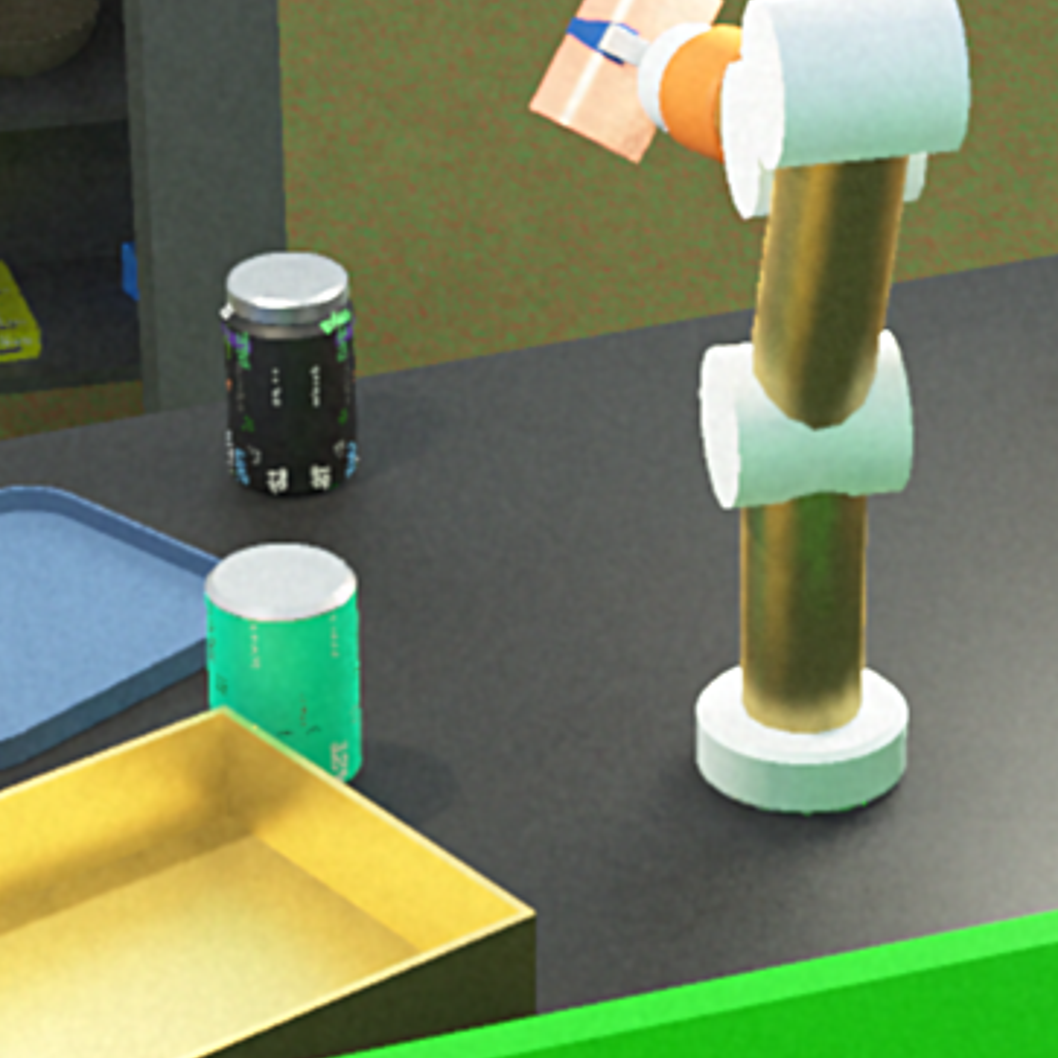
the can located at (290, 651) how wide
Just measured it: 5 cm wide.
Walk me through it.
Real size ≈ 5.0 cm (from the question)
So the width is 5.0 cm.
